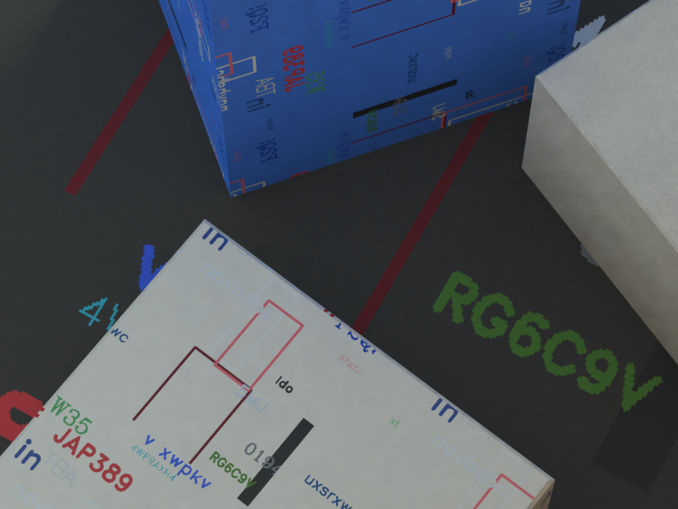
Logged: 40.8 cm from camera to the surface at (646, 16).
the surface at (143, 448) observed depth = 40.2 cm
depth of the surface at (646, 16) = 40.8 cm
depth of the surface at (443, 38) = 40.8 cm
